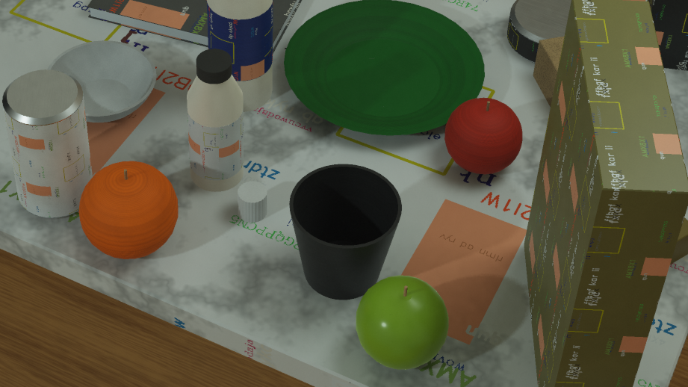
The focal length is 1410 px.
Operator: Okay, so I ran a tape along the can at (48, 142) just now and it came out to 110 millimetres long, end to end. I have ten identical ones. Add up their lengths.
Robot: That would be 1100 millimetres.
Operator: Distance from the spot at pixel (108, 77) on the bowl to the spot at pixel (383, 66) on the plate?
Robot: Straight line: 221 millimetres.
